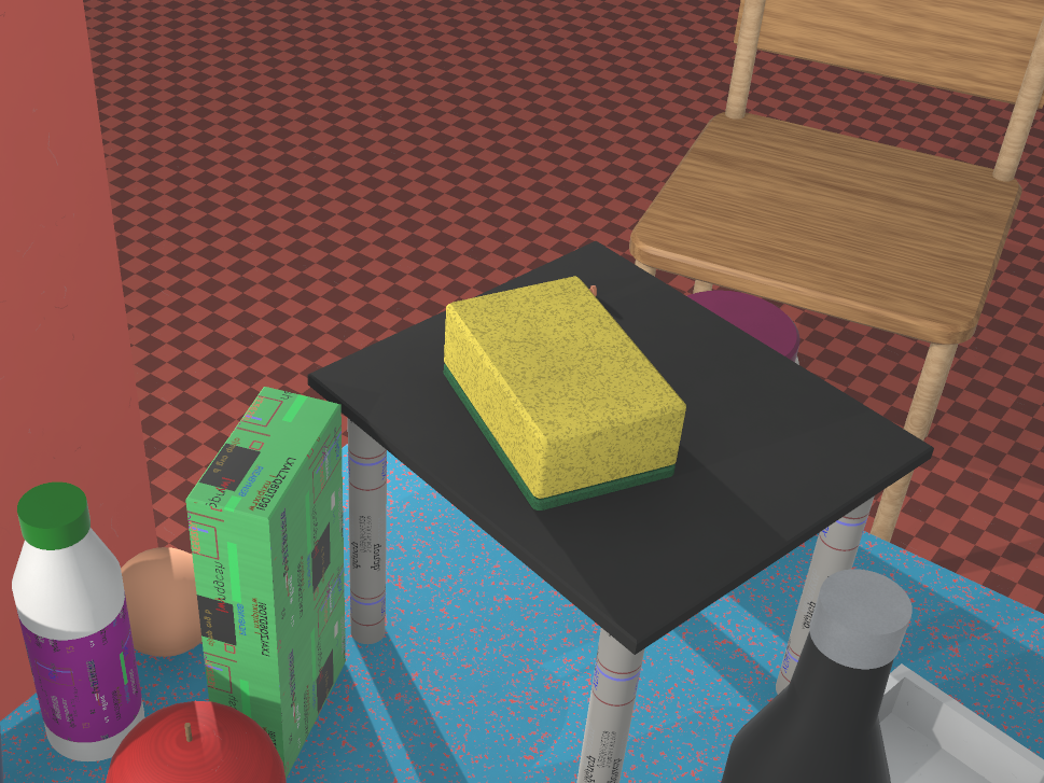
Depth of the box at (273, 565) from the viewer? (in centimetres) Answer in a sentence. The box at (273, 565) is at a depth of 60.9 cm.
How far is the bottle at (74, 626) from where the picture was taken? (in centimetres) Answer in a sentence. The range from the camera to the bottle at (74, 626) is 65 cm.
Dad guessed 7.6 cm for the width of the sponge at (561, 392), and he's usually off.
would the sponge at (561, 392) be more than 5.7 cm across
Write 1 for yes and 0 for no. 1
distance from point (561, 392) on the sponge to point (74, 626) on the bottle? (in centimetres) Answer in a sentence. The segment joining point (561, 392) on the sponge and point (74, 626) on the bottle has a length of 24.1 cm.
